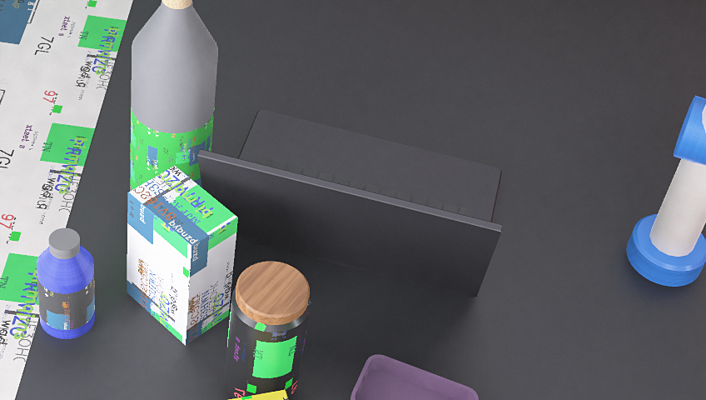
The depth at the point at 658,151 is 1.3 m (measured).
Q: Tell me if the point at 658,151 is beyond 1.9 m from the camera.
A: No
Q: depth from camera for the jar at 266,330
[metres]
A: Approximately 1 m
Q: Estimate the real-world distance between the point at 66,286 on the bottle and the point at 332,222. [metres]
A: Approximately 0.2 m
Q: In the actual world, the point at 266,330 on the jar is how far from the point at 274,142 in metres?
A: Approximately 0.3 m
